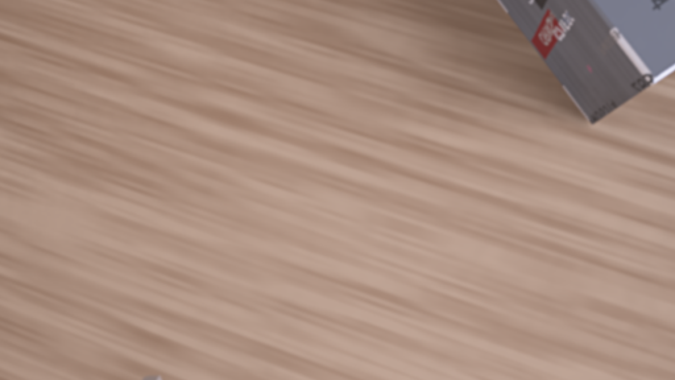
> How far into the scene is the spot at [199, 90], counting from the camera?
In camera coordinates, the spot at [199, 90] has a depth of 227 millimetres.
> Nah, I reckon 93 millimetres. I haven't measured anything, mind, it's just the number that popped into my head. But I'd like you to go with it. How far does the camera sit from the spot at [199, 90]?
The camera sees the spot at [199, 90] at a depth of 227 millimetres.
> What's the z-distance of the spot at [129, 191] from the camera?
The distance from the camera to the spot at [129, 191] is 229 millimetres.
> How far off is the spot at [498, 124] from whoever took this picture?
The camera is separated from the spot at [498, 124] by 207 millimetres.
